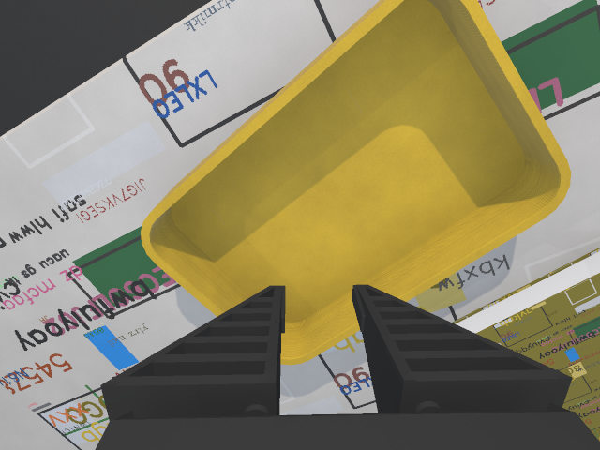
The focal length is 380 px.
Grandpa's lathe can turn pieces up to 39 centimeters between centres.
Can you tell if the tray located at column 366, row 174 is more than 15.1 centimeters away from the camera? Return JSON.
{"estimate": true}

